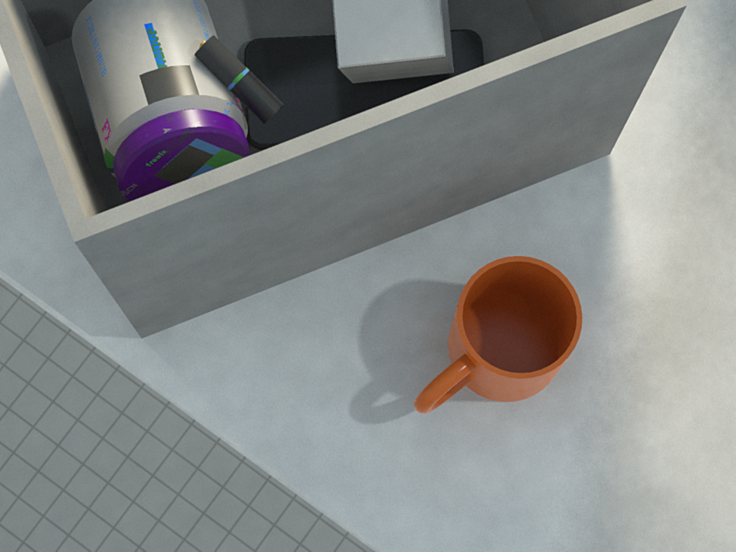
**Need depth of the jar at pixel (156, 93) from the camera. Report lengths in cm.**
75.6

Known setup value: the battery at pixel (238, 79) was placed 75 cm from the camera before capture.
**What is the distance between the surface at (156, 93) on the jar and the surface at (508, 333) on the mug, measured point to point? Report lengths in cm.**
25.5

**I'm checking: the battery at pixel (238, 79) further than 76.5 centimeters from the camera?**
no

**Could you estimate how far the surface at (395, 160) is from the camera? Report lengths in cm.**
73.9

